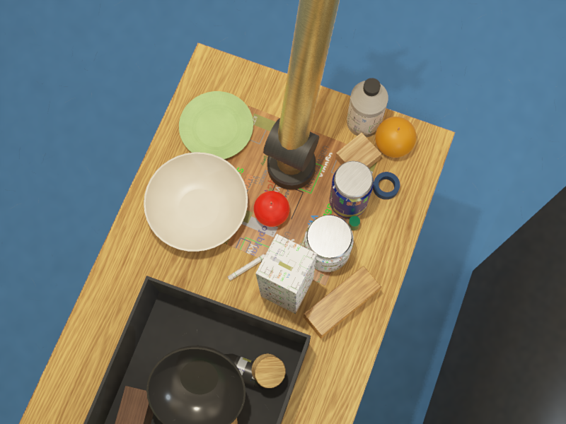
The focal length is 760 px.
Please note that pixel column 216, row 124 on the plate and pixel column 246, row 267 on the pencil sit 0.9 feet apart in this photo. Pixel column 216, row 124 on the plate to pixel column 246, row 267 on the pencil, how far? 0.9 feet
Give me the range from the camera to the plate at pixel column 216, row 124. about 4.5 feet
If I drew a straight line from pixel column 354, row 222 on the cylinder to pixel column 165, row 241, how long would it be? about 1.1 feet
